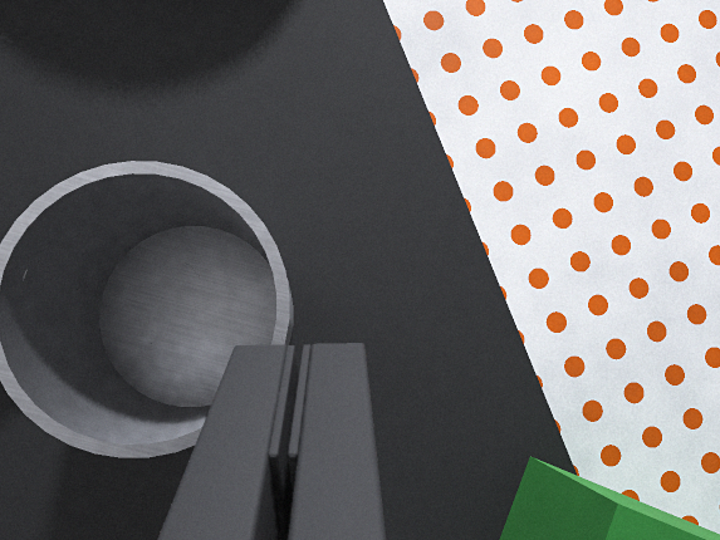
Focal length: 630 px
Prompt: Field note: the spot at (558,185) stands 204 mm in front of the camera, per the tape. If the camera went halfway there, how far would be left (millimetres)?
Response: 102 mm

